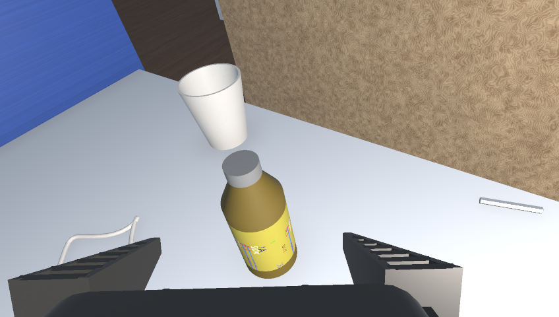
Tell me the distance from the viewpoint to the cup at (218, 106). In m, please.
~0.429 metres
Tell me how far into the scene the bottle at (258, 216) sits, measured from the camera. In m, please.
~0.265 metres
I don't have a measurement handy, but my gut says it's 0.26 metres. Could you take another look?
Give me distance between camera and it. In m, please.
~0.265 metres
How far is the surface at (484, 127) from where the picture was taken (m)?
~0.655 metres
